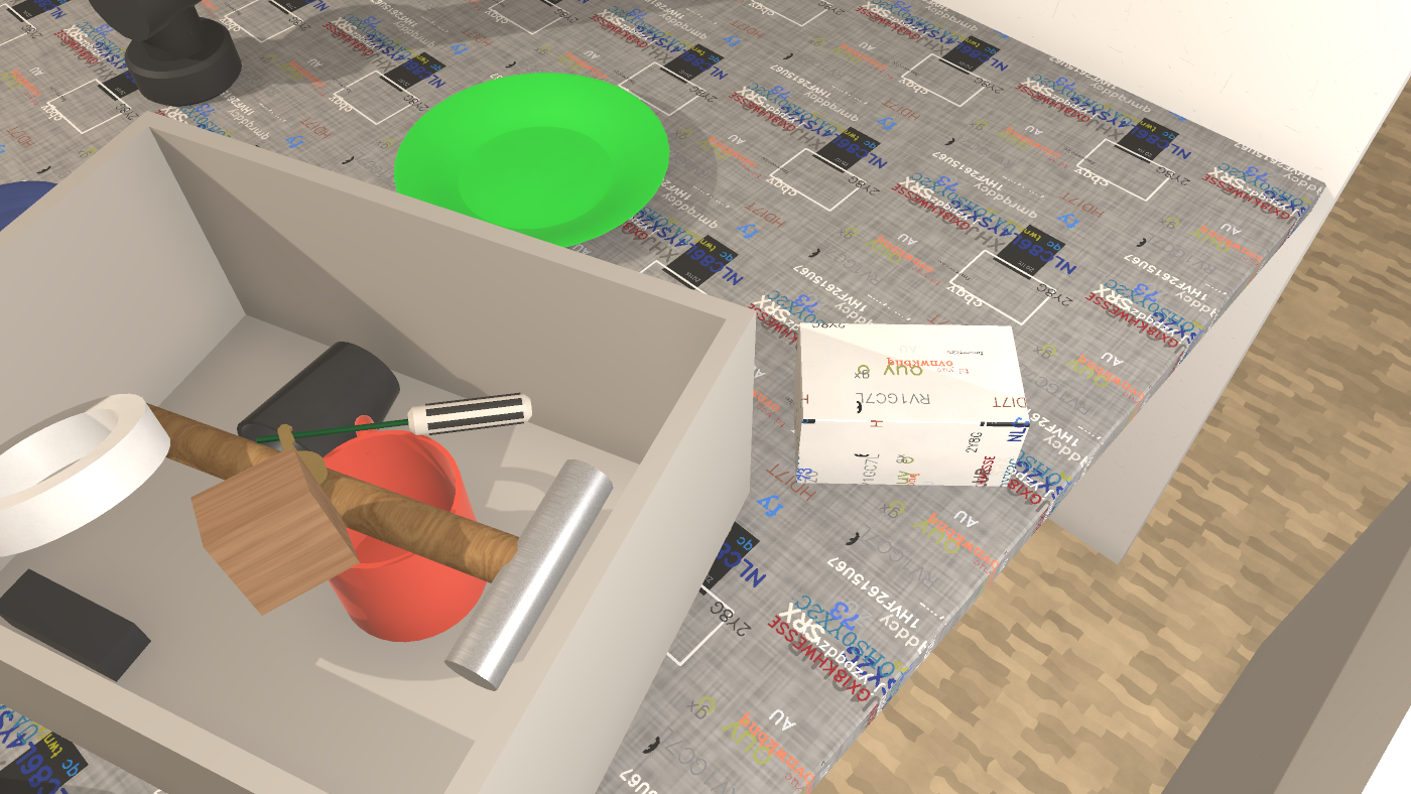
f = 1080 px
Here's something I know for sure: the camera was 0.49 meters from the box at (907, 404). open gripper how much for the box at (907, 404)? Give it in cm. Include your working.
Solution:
Distance = 49.0 cm (your figure)
Edges: (794, 402), (1026, 406)
Apparent size = sqrt((1026 - 794)^2 + (406 - 402)^2) = 232 px
Real size = distance * apparent size / focal length = 49.0 * 232 / 1080 = 10.5 cm
